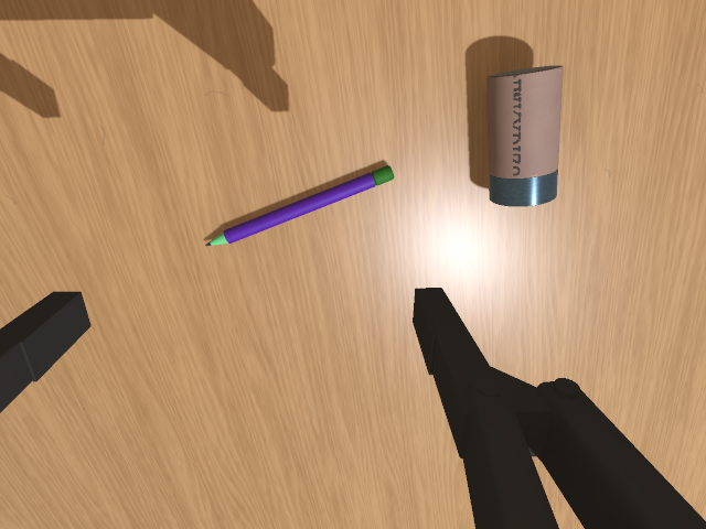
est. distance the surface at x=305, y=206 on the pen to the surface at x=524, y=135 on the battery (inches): 4.4
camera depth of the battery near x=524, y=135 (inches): 7.6
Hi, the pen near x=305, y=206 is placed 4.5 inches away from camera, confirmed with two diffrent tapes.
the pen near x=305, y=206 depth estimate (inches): 4.5
